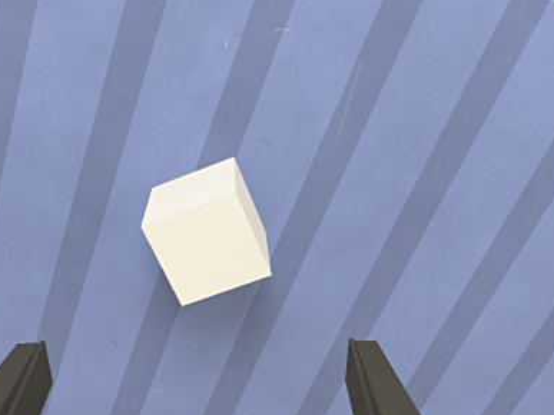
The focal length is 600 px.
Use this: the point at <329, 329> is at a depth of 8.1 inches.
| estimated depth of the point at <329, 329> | 8.1 inches |
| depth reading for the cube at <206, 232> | 6.2 inches |
